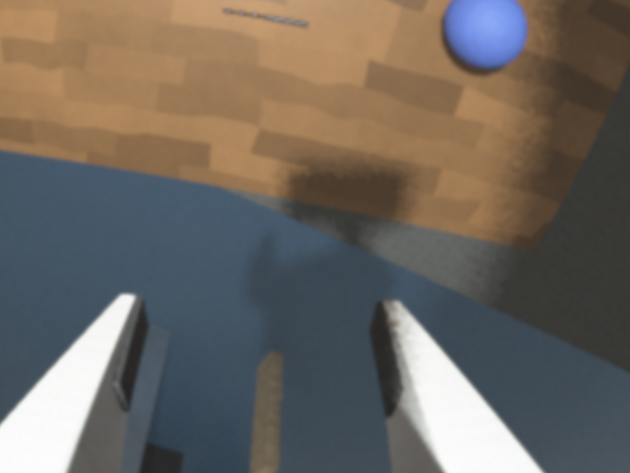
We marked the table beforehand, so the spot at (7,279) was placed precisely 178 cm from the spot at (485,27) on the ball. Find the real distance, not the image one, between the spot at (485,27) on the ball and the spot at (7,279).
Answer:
178 cm
